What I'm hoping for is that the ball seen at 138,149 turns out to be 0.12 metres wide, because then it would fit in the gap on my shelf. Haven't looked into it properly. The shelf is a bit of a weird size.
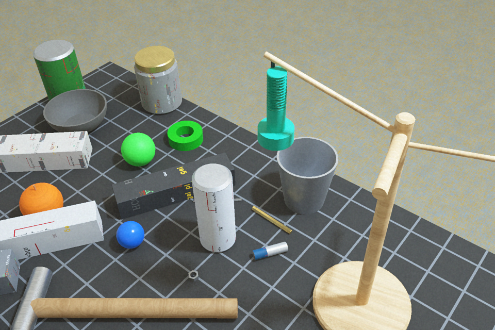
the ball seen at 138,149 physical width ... 0.054 metres
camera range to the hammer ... 0.657 metres
